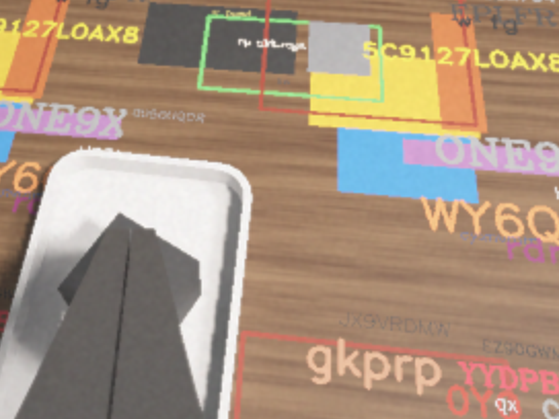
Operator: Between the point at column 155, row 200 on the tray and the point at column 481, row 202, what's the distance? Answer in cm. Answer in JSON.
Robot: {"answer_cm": 13.4}
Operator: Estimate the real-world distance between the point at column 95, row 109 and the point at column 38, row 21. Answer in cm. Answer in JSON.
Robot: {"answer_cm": 6.5}
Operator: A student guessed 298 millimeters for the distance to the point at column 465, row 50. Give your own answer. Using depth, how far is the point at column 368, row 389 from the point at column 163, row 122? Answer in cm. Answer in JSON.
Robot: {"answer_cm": 14}
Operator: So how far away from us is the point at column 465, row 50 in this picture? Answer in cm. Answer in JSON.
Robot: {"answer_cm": 30.7}
